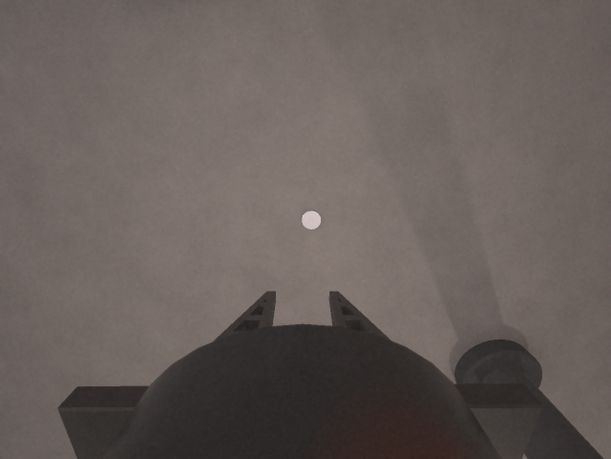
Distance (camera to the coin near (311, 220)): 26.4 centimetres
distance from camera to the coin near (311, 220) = 26.4 centimetres
